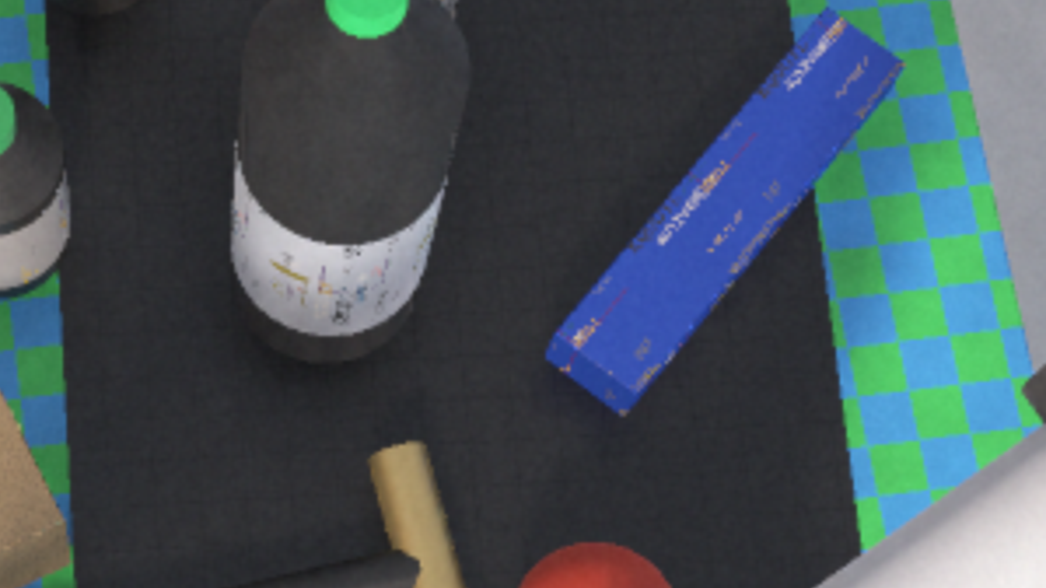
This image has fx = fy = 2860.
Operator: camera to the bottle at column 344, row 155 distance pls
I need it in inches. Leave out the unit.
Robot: 42.6
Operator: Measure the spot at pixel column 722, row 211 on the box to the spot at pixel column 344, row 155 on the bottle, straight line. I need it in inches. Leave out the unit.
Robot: 11
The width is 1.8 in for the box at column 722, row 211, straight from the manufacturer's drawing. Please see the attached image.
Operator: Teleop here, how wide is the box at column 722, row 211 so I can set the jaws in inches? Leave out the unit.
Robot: 1.8
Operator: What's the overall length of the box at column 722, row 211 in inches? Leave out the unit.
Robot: 8.3
